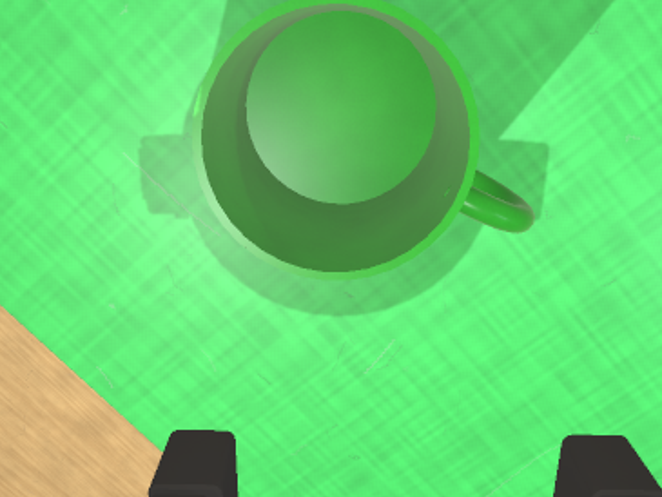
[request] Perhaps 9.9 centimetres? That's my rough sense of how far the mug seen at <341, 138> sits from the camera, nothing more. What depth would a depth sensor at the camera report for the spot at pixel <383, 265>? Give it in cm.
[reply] 21 centimetres
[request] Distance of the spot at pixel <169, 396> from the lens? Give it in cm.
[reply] 33.6 centimetres
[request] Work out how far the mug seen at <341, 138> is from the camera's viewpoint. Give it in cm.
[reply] 28.3 centimetres
